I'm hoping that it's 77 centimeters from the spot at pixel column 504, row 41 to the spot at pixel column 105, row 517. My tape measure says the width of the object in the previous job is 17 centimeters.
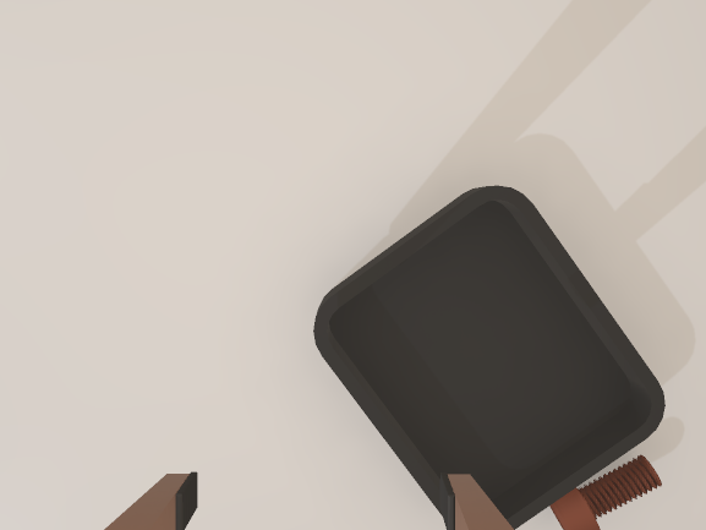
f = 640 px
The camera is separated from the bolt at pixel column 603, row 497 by 22 centimeters.
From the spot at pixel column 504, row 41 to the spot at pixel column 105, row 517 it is 22 centimeters.
